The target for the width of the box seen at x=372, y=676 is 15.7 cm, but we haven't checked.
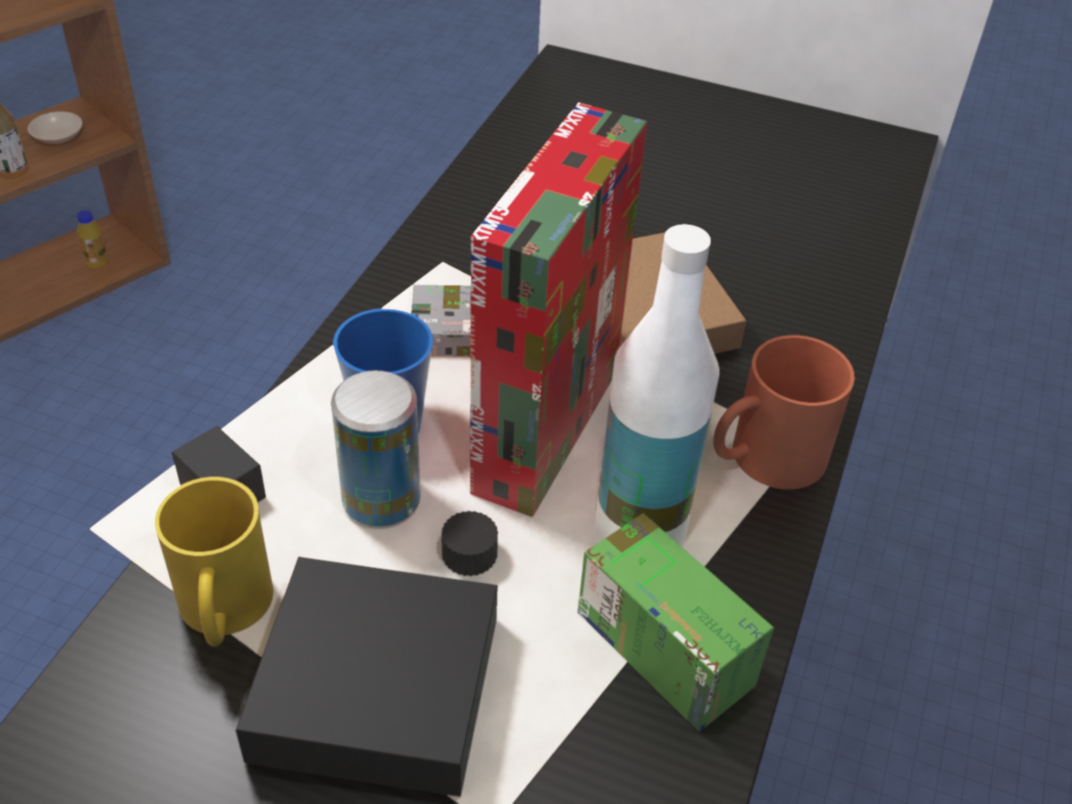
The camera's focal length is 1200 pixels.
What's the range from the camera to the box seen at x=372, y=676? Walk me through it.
True span ≈ 15.7 cm
Opposite edges: (262, 656), (481, 691)
Span in pixels = sqrt((481 - 262)^2 + (691 - 656)^2) = 222 px
Depth = focal length * true span / span in pixels = 1200 * 15.7 / 222 = 84.9 cm
